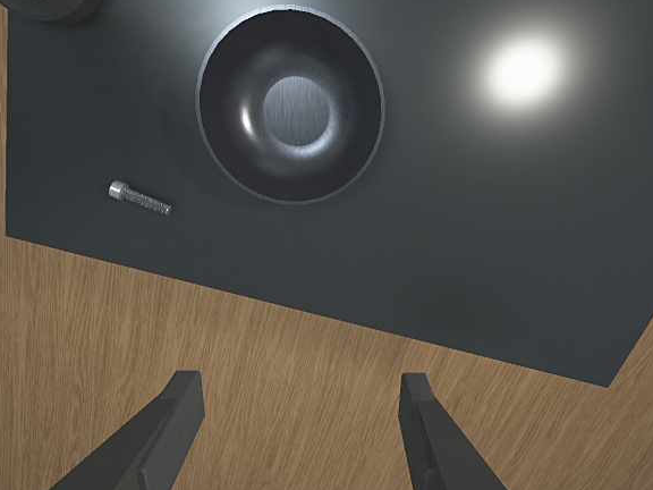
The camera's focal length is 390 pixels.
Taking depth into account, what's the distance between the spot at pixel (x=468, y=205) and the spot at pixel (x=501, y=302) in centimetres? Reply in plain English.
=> Somewhere around 11.4 centimetres.
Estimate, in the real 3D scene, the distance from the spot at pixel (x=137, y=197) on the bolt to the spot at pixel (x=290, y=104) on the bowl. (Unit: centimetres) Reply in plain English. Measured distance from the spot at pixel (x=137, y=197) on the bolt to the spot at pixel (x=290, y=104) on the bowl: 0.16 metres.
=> I'll go with the given 16 centimetres.
